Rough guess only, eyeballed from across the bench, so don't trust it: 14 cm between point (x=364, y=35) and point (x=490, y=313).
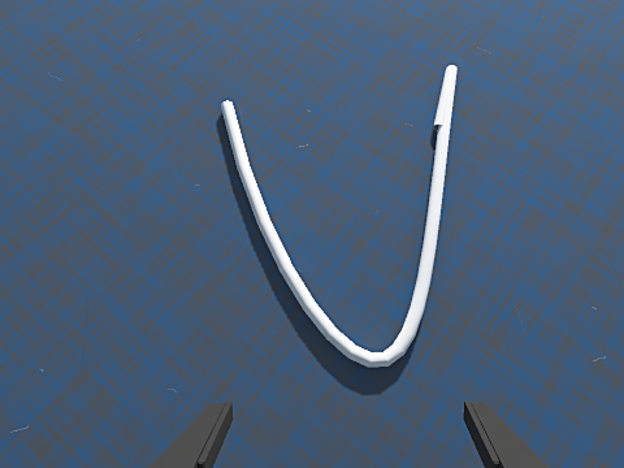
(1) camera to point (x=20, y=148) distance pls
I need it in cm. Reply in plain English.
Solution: 23.9 cm.
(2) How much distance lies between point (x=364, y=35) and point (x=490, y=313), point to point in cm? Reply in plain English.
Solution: It's about 18.2 cm.
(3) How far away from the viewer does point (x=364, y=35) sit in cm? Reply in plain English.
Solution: About 26.3 cm.
